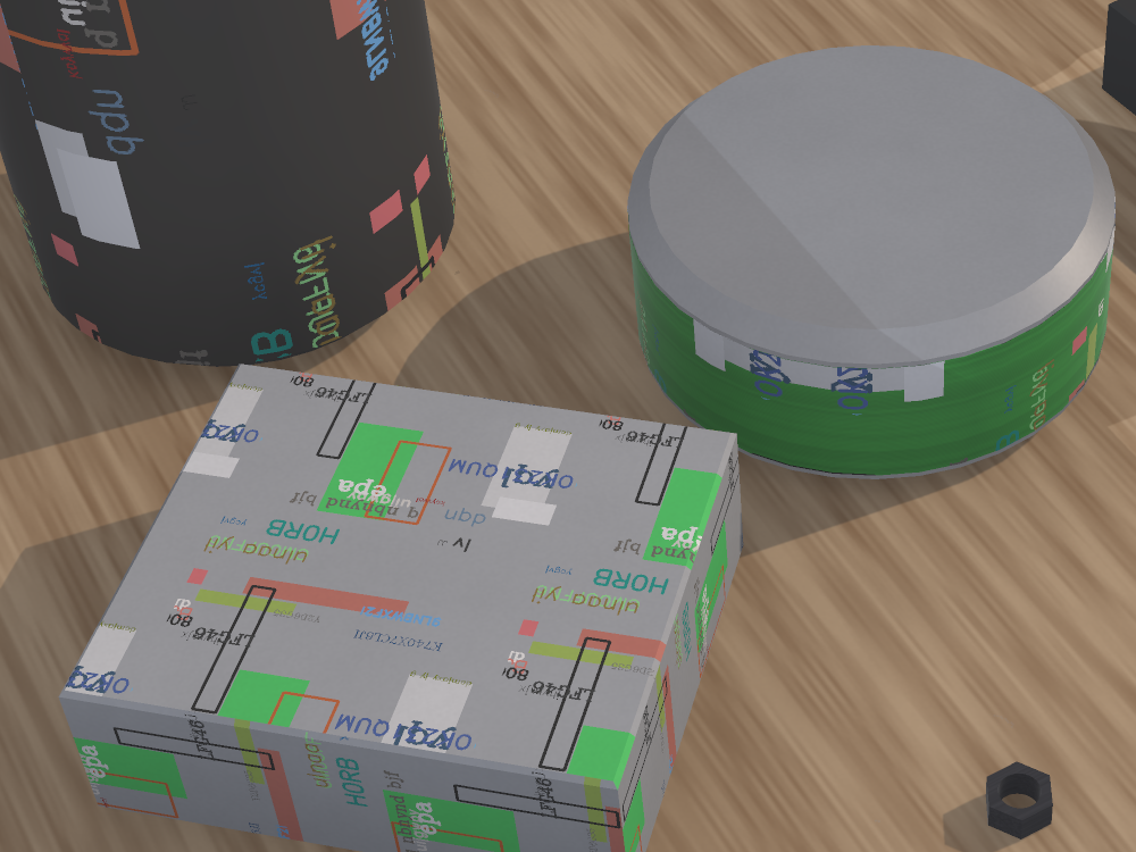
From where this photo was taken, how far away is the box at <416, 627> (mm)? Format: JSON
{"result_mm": 379}
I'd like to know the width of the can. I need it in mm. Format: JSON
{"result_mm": 81}
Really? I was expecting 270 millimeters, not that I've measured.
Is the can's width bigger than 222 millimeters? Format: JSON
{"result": false}
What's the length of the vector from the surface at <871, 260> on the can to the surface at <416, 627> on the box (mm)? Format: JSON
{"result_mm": 101}
